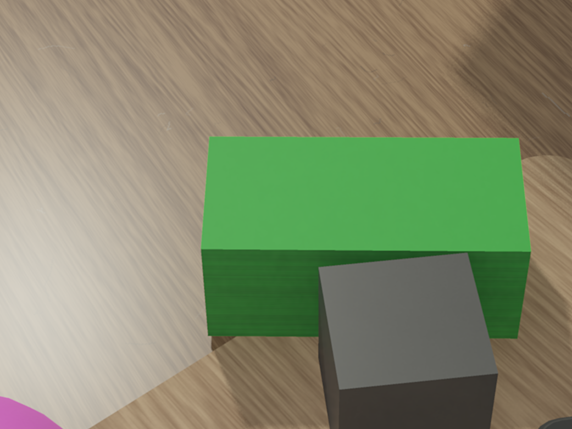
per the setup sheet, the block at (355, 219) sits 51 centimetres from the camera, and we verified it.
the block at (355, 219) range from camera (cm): 51
